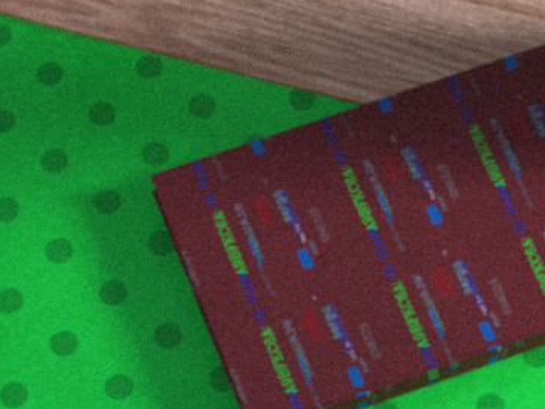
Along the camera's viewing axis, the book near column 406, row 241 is 123 cm out.
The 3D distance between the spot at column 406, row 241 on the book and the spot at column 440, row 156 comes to 4 cm.
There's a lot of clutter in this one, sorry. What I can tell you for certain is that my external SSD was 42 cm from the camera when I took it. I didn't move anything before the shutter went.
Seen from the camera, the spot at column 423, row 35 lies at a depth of 130 cm.
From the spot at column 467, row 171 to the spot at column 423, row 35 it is 8 cm.
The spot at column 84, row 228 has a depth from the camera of 126 cm.
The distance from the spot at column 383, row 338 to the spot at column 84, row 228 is 14 cm.
